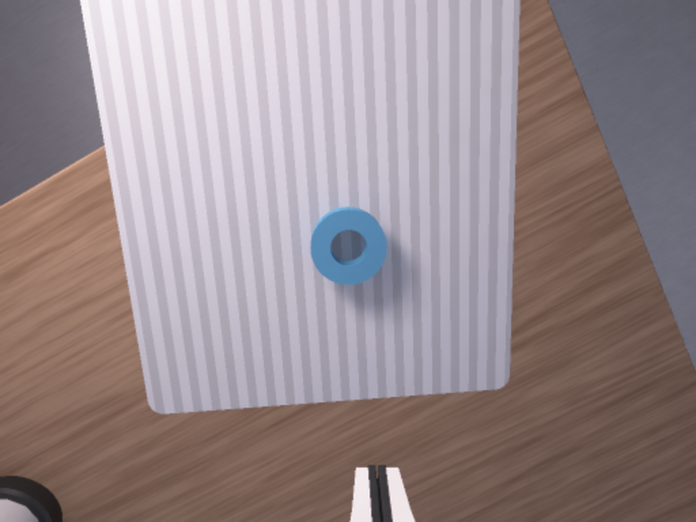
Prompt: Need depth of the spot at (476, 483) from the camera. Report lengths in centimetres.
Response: 50.3

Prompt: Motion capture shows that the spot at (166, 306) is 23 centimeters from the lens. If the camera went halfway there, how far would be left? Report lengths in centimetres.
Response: 11.5

